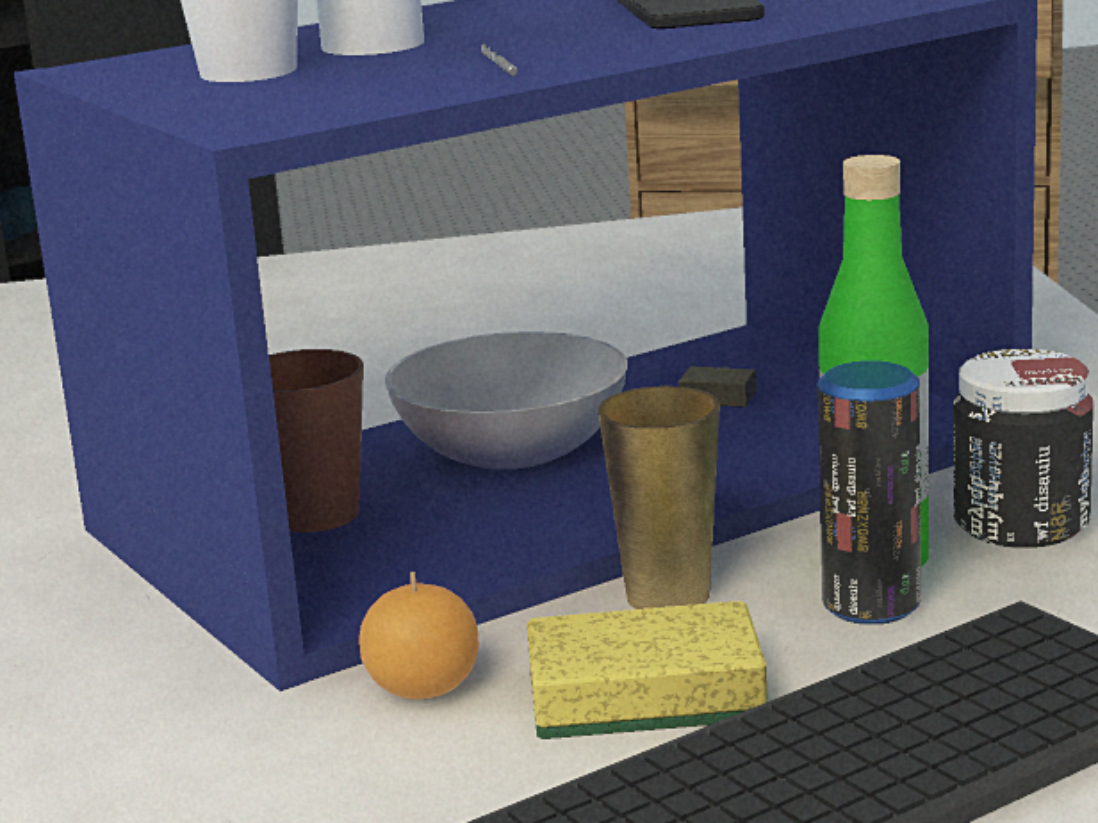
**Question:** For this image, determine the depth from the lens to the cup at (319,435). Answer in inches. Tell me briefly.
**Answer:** 49.1 inches, roughly.

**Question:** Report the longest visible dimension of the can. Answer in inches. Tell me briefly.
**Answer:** I'd say 5.5 inches.

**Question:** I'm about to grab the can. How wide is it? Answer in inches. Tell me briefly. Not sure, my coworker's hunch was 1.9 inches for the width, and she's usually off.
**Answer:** 2 inches

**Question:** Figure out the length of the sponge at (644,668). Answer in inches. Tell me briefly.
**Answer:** Approximately 4.5 inches.

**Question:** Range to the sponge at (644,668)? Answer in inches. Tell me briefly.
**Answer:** Somewhere near 41.3 inches.

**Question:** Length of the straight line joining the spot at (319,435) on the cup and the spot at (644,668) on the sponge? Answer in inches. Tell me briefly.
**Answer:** It comes to 11.5 inches.

